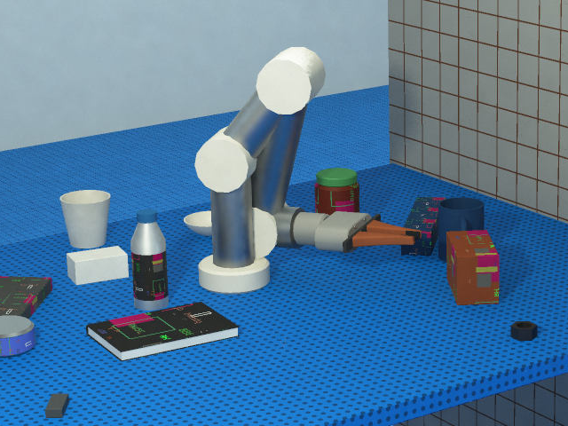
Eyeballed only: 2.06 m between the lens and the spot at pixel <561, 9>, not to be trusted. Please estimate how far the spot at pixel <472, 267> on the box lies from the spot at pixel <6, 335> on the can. Looks like 0.68 m.
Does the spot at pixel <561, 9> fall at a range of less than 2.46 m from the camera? No.
